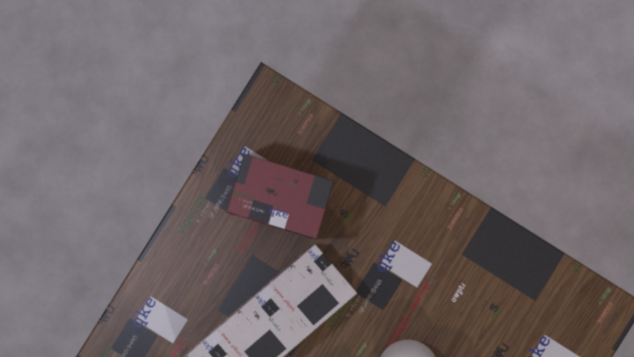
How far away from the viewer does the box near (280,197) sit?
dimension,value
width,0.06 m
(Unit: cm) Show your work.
True size ≈ 6.0 cm (as stated)
Edge pixels: (271, 226), (288, 168)
Size in the image = √((288 − 271)² + (226 − 168)²) = 60 px
Focal length ≈ 3250 px
Depth = focal length × true size / size in the image = 3250 × 6.0 / 60 = 325.0 cm
